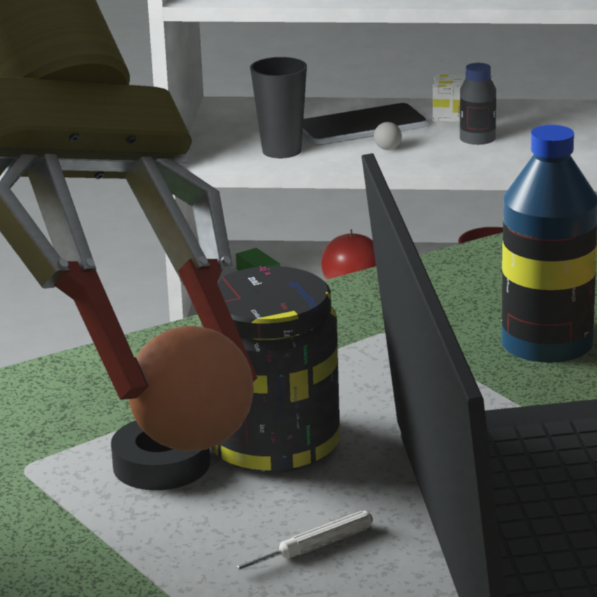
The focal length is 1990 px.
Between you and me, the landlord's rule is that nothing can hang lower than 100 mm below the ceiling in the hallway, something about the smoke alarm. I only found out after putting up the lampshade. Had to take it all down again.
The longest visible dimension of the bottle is 171 mm.
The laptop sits 1266 mm from the camera.
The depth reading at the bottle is 1387 mm.
